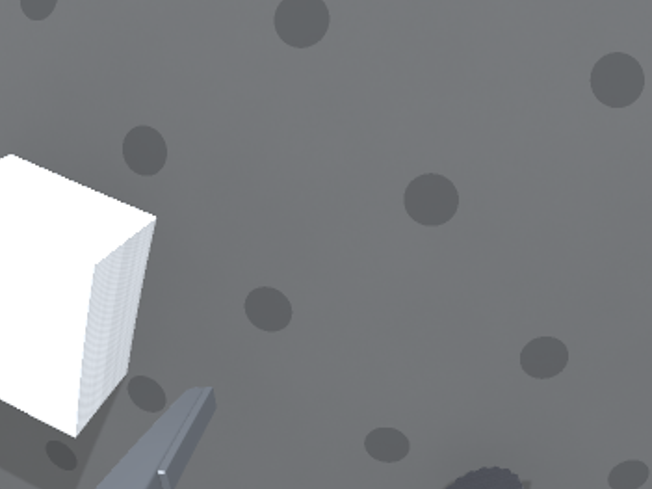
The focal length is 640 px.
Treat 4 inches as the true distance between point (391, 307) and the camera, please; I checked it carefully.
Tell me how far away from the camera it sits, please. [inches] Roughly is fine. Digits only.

4

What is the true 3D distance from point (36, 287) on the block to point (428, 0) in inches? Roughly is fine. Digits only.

3

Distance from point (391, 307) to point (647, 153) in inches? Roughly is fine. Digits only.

2

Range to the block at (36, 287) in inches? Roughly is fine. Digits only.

3

